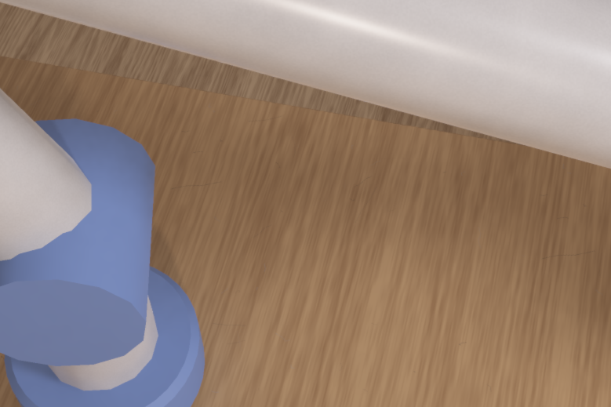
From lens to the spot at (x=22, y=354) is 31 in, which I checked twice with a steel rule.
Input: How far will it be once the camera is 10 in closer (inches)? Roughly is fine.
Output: 21 in.
